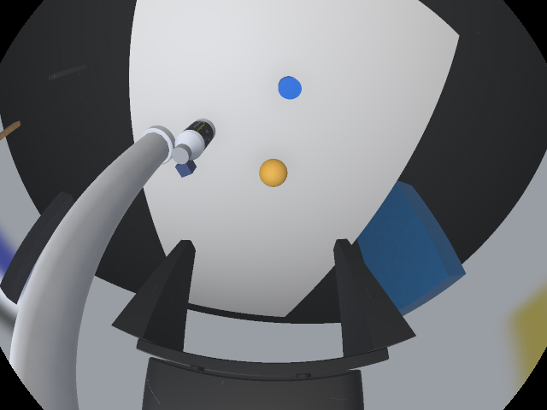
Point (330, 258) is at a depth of 634 mm.
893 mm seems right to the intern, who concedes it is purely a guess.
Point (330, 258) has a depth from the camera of 634 mm.
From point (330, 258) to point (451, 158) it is 1527 mm.
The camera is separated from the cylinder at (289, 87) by 257 mm.
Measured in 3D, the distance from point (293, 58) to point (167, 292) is 350 mm.
